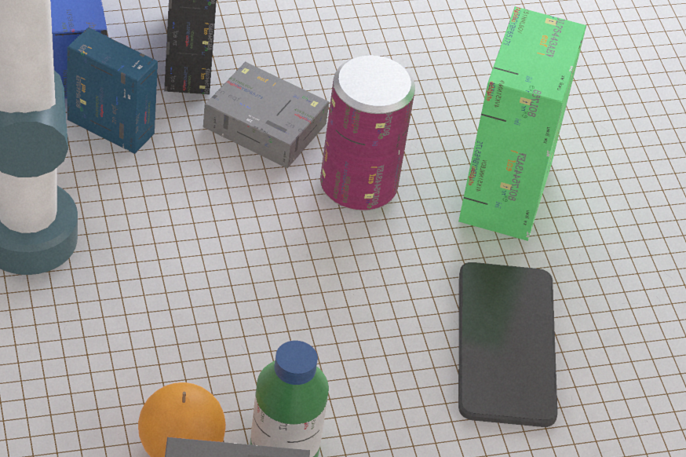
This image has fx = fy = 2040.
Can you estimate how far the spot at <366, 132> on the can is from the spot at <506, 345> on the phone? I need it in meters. 0.2 metres.
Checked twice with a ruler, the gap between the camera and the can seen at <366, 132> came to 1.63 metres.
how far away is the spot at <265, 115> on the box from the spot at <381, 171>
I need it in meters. 0.12 metres.
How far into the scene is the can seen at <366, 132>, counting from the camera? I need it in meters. 1.63 metres.
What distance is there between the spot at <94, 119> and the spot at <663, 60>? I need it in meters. 0.53 metres.
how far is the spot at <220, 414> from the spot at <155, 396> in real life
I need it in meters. 0.05 metres.
